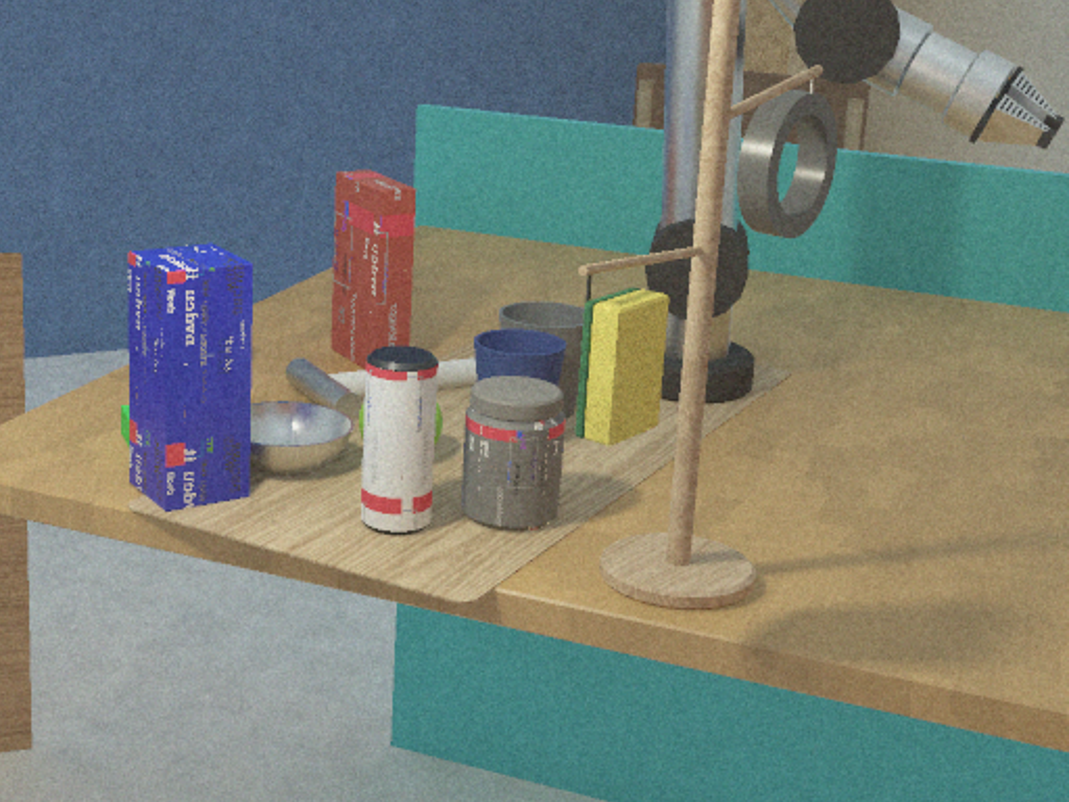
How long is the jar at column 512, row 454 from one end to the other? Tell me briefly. I make the jar at column 512, row 454 about 0.12m.
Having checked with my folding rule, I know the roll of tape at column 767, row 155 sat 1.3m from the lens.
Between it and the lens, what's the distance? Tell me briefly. No need to estimate: it's 1.3m.
